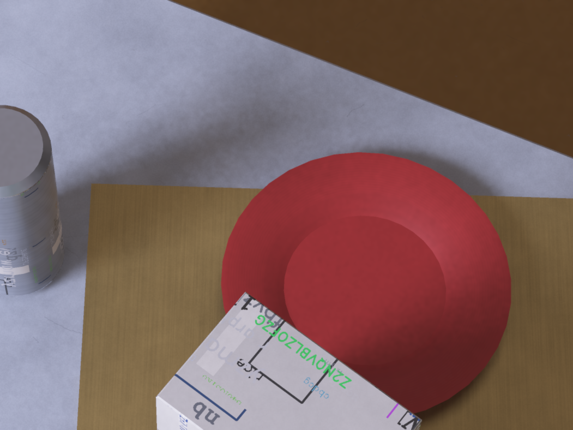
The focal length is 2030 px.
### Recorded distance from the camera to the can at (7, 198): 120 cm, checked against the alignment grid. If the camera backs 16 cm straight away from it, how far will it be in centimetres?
136 cm

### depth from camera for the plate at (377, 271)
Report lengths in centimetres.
About 134.9 cm

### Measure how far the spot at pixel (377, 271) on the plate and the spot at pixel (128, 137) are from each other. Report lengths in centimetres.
About 19.5 cm

